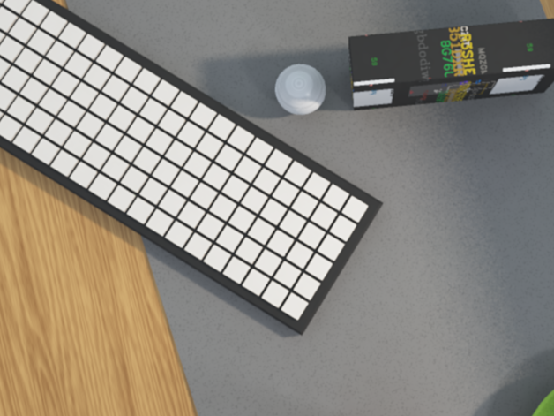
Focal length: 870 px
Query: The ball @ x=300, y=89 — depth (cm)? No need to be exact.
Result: 72
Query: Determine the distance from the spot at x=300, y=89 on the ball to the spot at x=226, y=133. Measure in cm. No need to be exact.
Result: 8
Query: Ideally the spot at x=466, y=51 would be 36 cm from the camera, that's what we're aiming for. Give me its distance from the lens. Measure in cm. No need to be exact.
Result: 66
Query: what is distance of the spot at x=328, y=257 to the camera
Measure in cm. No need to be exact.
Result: 73
